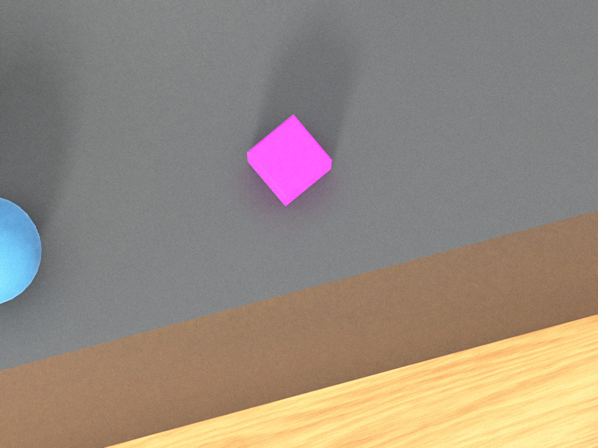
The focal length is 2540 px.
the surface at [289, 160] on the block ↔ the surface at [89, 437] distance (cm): 45
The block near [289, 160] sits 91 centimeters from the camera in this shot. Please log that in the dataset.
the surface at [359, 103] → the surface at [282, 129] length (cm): 4
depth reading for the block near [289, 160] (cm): 91
